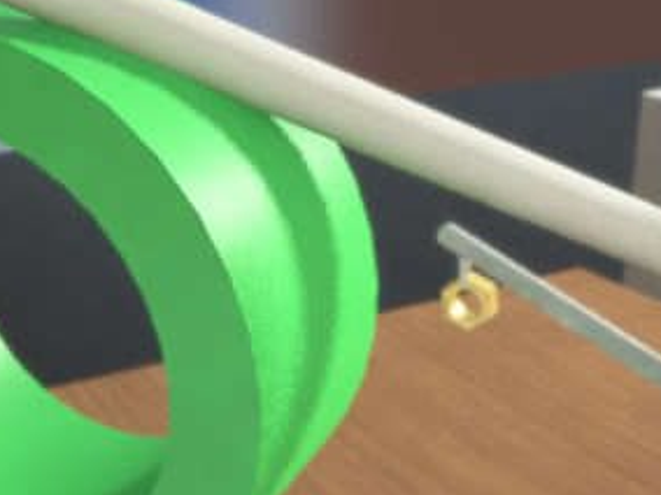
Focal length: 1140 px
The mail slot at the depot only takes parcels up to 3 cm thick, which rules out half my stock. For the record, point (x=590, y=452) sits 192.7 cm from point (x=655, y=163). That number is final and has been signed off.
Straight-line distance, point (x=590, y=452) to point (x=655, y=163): 192.7 cm.
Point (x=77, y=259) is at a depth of 336.5 cm.
